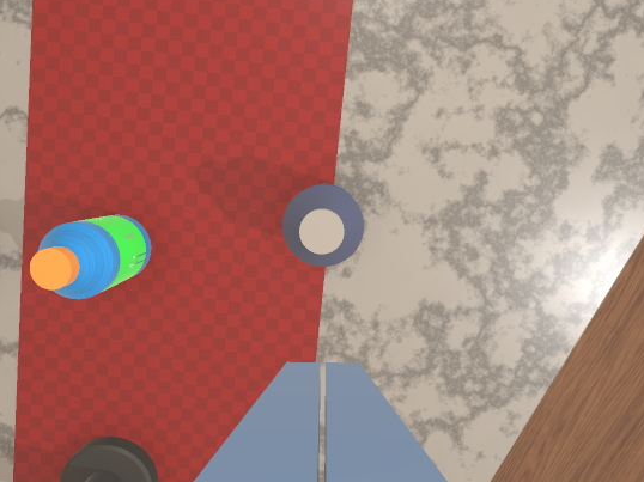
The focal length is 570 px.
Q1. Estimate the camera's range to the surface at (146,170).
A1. Approx. 52.5cm

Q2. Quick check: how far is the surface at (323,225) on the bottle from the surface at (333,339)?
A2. Approx. 19.2cm

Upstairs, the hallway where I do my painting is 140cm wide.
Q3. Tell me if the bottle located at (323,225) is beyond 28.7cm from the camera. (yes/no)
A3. Yes

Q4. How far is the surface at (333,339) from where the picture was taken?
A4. Approx. 54cm

